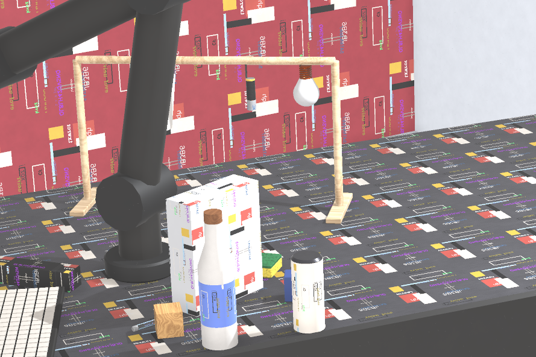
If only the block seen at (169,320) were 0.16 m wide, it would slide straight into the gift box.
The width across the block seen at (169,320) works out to 0.05 m.
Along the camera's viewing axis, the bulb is 3.22 m out.
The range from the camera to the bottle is 2.64 m.
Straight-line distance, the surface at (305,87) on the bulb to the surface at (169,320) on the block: 0.69 m.
